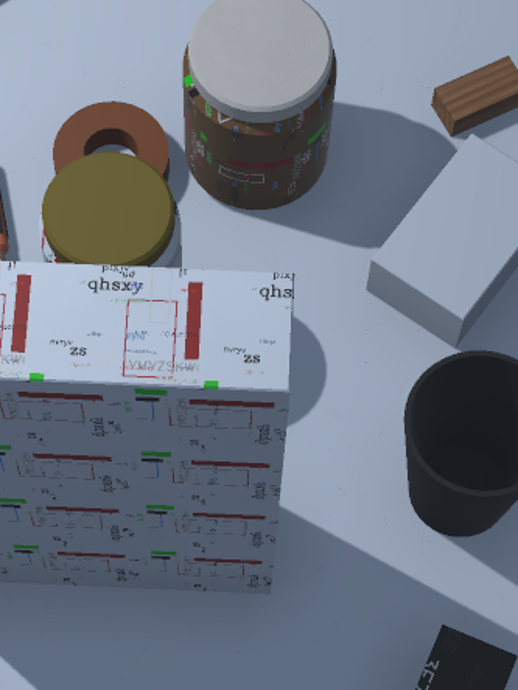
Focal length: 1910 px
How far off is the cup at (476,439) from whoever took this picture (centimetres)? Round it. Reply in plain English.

That's 107 centimeters.

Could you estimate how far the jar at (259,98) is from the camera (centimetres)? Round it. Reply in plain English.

I'd estimate 104 centimeters.

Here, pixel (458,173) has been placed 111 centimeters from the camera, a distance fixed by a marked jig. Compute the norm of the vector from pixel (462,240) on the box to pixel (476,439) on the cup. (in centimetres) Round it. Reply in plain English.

Straight line: 11 centimeters.

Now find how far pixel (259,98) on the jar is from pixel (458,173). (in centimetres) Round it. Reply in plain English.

It comes to 14 centimeters.

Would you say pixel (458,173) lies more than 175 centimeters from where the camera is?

No

